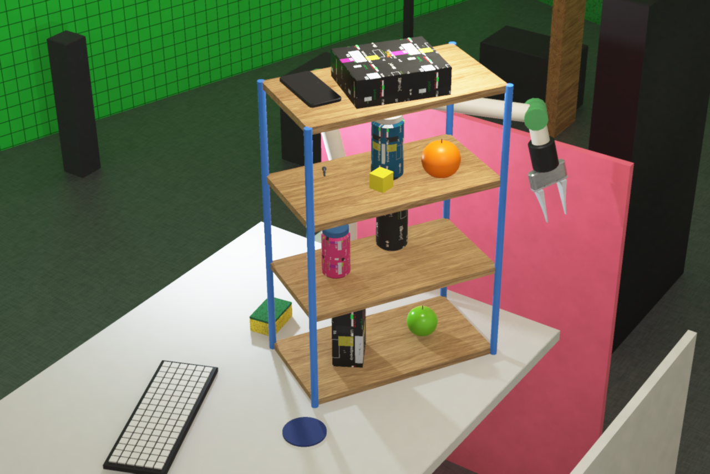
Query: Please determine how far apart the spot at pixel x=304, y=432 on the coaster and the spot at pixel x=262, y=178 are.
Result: 1.7 ft
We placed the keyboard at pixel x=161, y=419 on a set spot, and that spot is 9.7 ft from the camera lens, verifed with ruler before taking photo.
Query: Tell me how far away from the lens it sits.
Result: 9.7 ft
